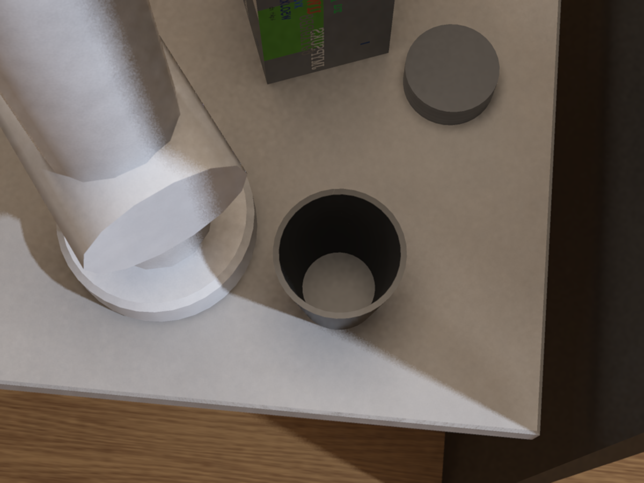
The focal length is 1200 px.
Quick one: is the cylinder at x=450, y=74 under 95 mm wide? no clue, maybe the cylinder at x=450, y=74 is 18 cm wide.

yes

